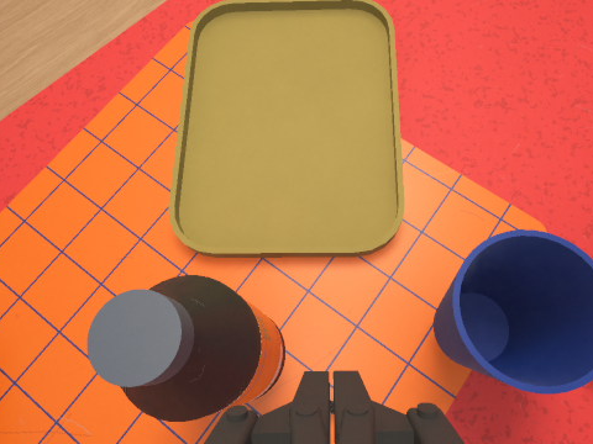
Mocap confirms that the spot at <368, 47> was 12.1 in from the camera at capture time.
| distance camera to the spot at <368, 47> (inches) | 12.1 |
